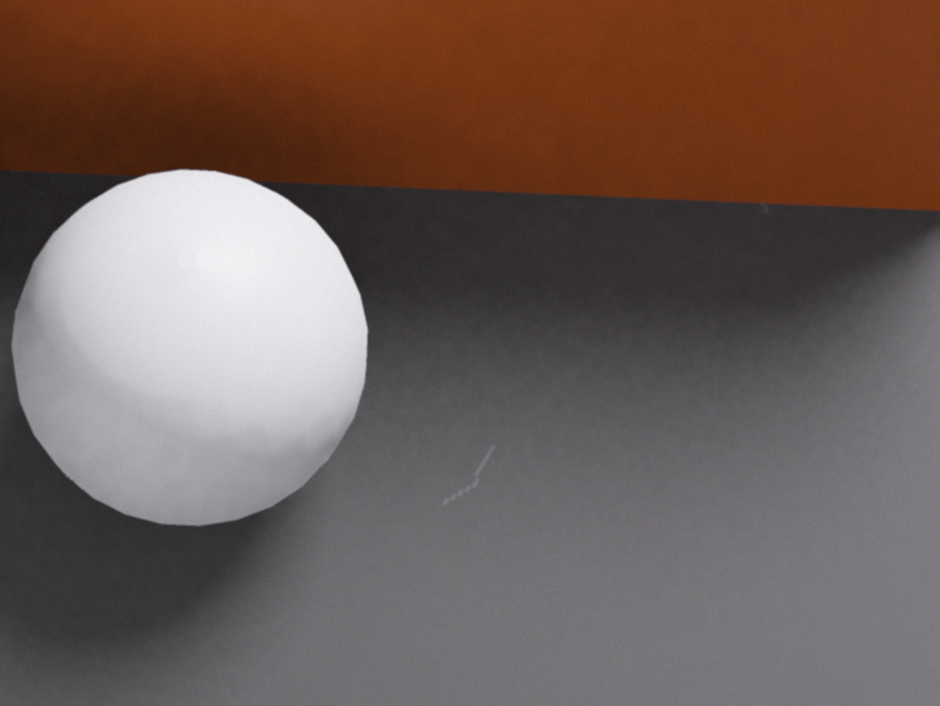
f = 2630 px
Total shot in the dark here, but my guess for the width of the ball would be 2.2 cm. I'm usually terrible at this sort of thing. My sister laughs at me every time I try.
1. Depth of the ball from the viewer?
39.4 cm.
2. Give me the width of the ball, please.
5.5 cm.
